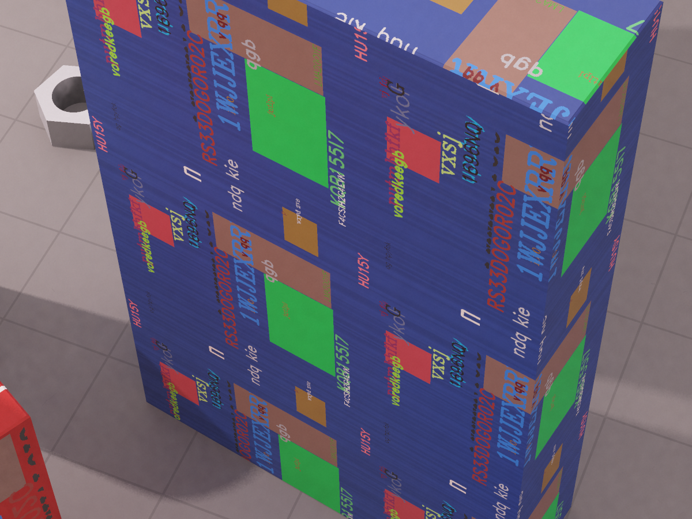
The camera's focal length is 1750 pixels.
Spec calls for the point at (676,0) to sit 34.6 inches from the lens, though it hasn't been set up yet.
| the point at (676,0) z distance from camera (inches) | 37.9 |
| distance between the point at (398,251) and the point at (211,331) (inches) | 5.9 |
